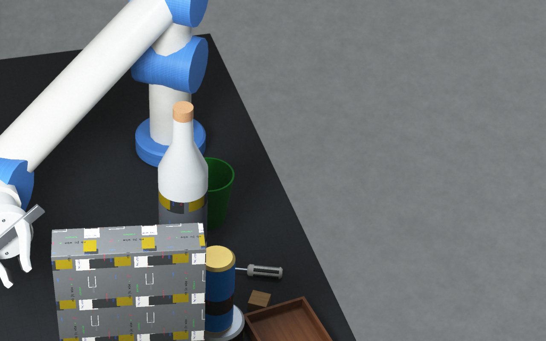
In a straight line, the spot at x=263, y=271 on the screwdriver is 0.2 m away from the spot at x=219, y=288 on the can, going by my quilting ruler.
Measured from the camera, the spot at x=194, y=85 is 1.89 m away.
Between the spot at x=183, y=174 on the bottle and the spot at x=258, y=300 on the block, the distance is 0.23 m.
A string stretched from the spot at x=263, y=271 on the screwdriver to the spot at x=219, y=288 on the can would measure 0.2 m.
